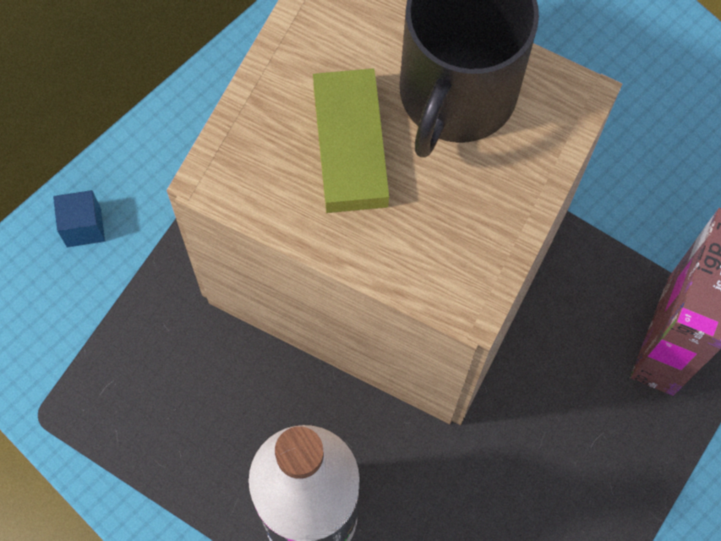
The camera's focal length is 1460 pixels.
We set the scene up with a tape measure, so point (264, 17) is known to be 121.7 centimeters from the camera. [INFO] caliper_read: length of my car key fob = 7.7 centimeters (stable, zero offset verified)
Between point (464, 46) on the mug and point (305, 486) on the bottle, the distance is 30 centimeters.
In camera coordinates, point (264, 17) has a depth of 121.7 centimeters.
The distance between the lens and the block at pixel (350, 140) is 90.8 centimeters.
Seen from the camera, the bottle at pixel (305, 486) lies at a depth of 86.8 centimeters.
